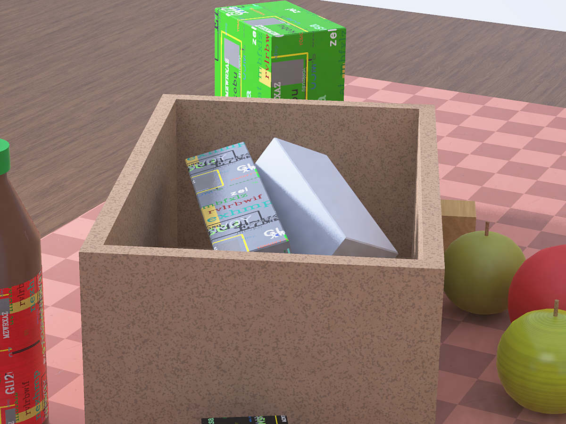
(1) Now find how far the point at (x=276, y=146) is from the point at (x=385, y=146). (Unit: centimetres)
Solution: 13
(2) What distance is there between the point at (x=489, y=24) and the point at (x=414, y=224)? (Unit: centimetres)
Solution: 456
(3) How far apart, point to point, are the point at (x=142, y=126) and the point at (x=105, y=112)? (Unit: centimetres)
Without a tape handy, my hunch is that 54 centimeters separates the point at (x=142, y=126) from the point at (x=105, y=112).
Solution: 17
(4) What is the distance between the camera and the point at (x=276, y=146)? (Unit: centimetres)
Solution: 97
